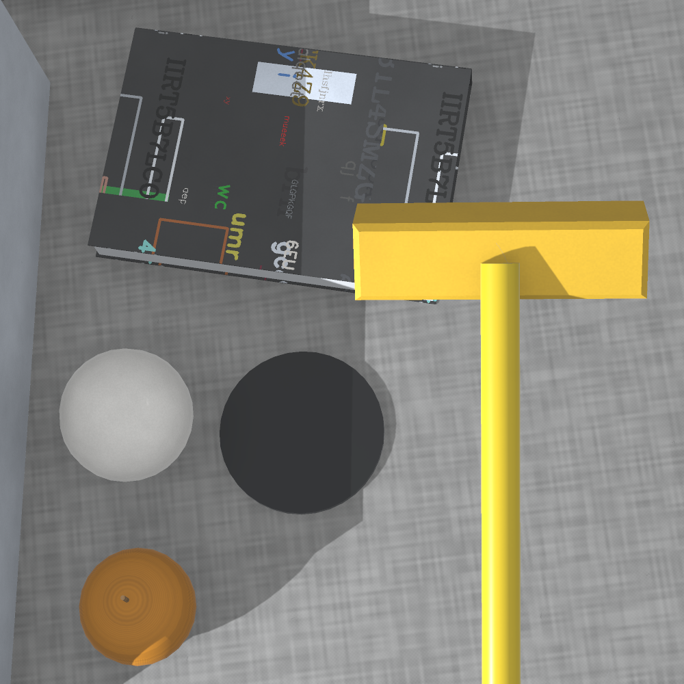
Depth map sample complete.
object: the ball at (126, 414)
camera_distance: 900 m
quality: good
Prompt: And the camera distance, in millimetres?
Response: I think there's been a mix-up: it looks like 900 mm, not 900 m.

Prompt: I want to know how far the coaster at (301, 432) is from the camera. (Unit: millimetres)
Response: About 959 mm.

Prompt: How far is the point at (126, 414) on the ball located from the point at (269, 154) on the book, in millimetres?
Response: About 184 mm.

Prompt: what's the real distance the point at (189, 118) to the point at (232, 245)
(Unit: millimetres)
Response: About 83 mm.

